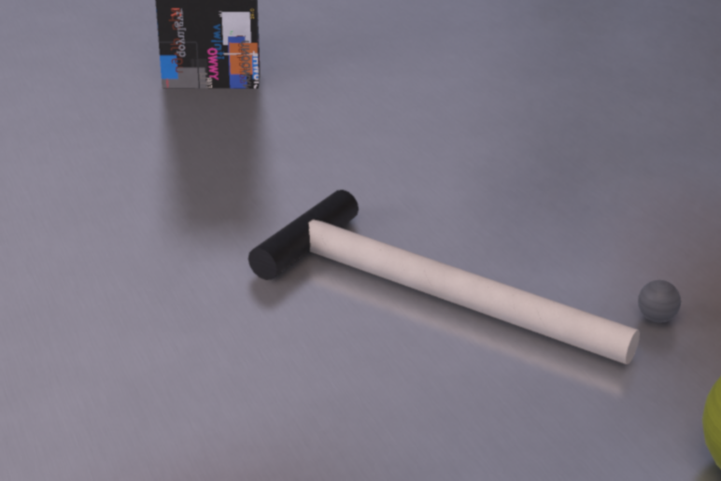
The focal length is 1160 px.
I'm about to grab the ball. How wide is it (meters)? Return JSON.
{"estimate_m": 0.03}
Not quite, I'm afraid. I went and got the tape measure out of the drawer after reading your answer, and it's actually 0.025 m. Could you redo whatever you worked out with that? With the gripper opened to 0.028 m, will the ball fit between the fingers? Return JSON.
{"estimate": true}
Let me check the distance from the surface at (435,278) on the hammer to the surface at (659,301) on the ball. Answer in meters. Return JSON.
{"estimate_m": 0.136}
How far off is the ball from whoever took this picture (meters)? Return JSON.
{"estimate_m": 0.696}
